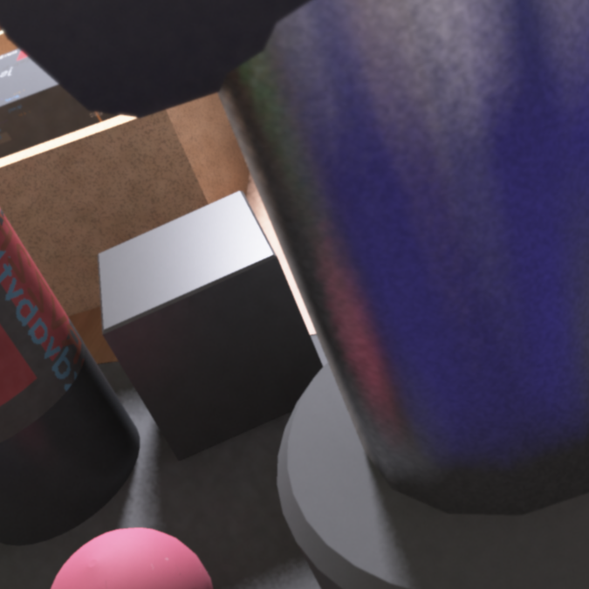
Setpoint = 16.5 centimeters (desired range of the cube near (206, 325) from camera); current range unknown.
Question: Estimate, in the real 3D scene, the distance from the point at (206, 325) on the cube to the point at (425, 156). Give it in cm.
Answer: 13 centimetres

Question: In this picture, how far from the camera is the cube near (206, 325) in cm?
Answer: 22.8 centimetres

